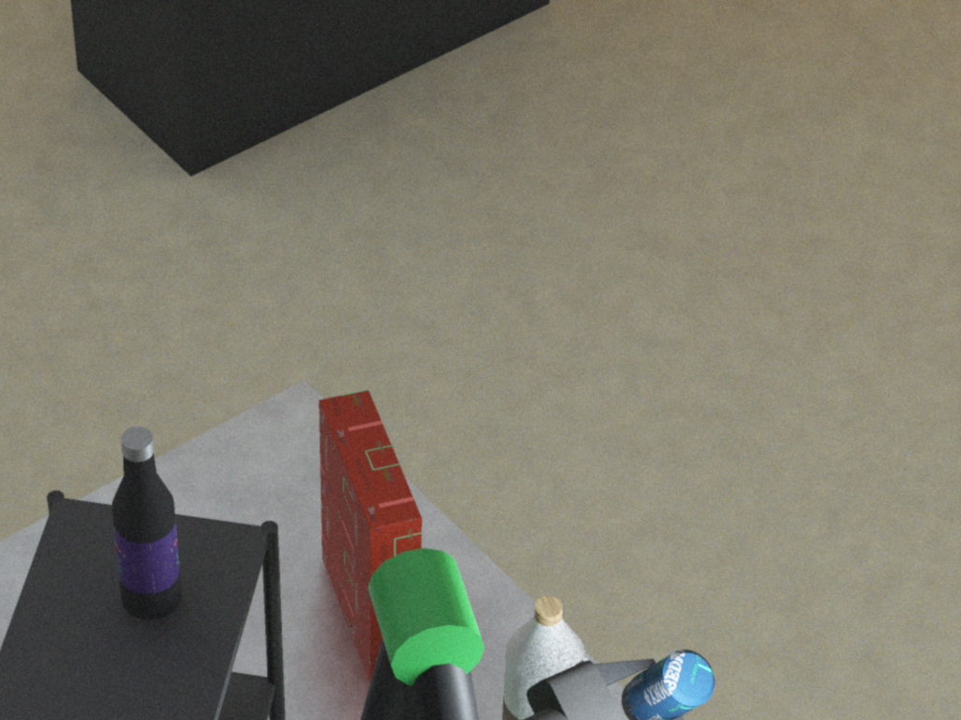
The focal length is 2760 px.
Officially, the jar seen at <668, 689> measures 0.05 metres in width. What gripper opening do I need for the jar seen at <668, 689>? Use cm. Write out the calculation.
Actual size ≈ 5.0 cm (from the question)
Answer: 5.0 cm
